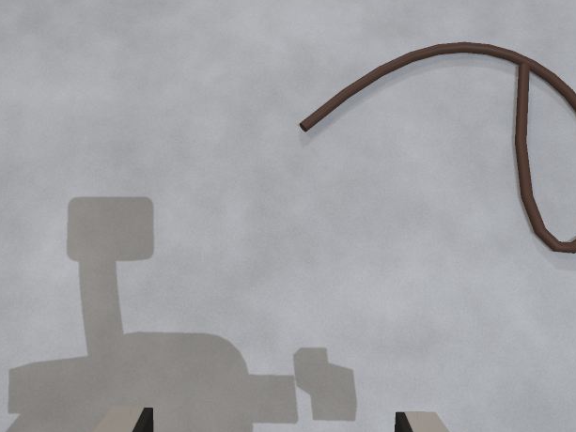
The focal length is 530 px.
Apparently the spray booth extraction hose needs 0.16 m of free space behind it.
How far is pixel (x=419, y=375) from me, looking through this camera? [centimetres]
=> The camera is 23.7cm from pixel (x=419, y=375).
